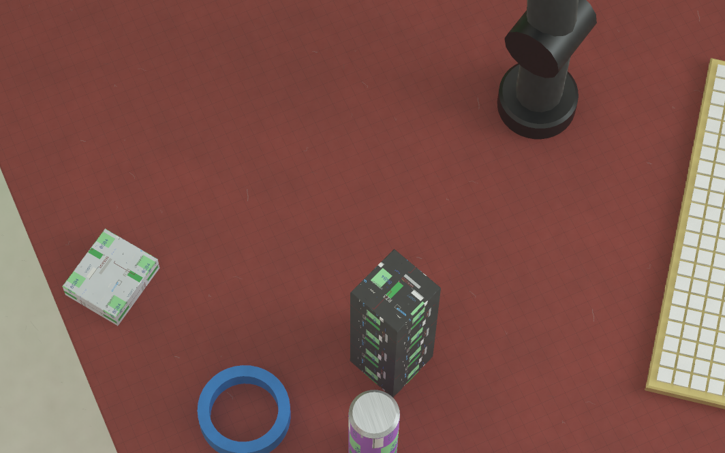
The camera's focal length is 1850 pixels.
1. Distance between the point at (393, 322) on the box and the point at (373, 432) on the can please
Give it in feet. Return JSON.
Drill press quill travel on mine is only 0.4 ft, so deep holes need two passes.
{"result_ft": 0.4}
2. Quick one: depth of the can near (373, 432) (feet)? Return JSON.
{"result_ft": 6.2}
